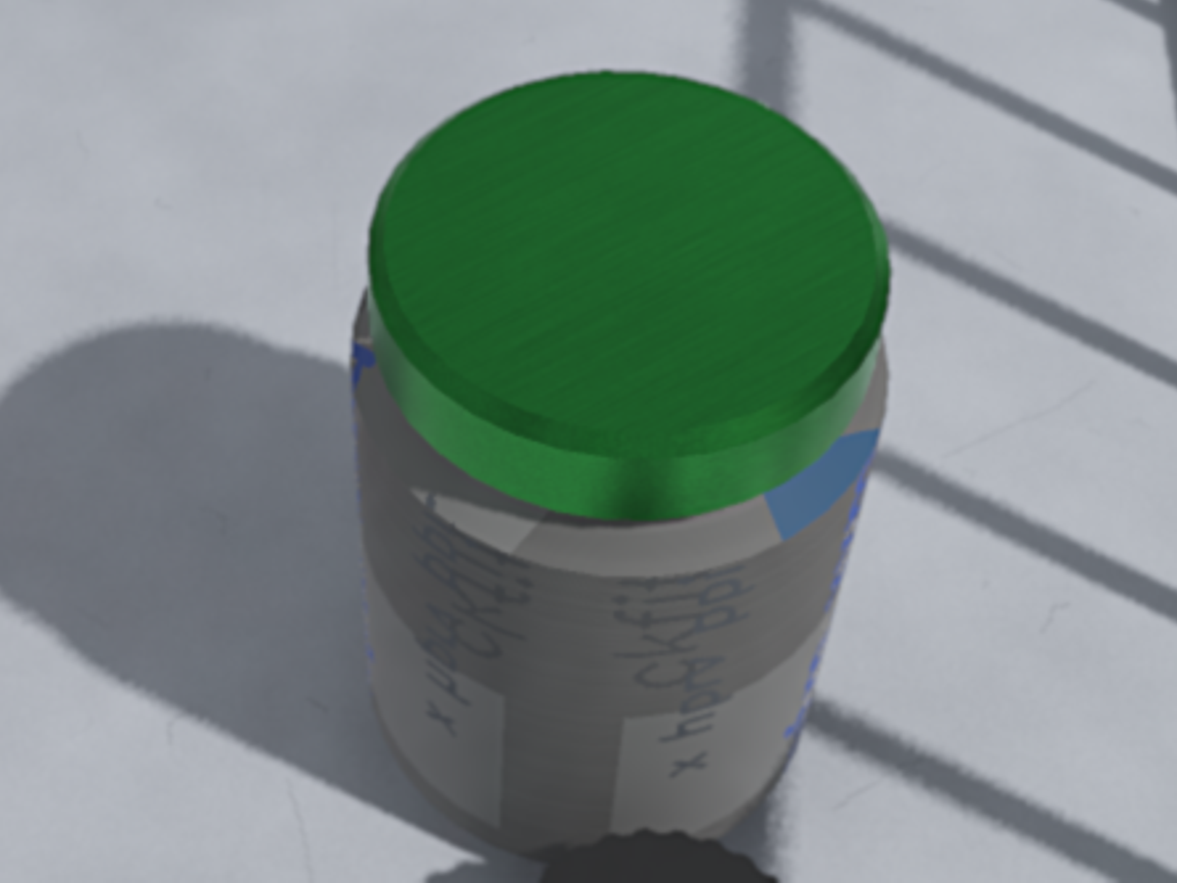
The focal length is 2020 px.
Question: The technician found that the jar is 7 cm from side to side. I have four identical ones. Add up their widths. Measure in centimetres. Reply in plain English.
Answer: That comes to 28 cm.

